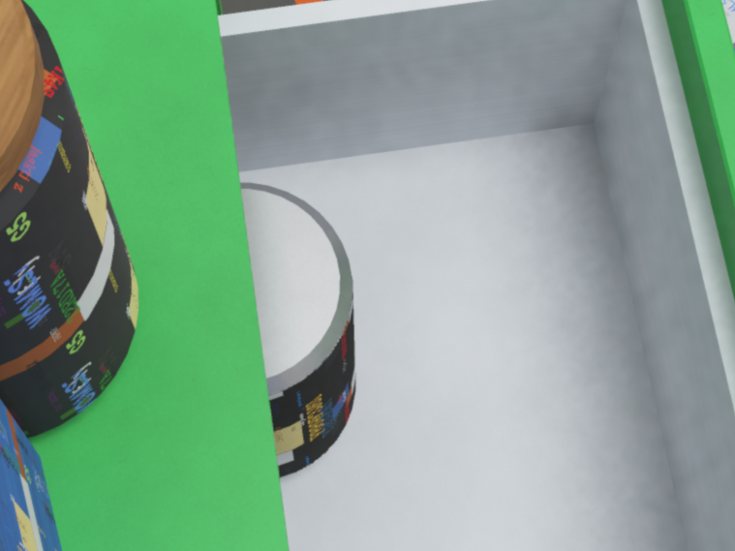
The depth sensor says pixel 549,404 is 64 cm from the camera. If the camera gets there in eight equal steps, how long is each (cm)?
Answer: 8
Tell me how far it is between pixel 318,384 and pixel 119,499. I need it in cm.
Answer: 10
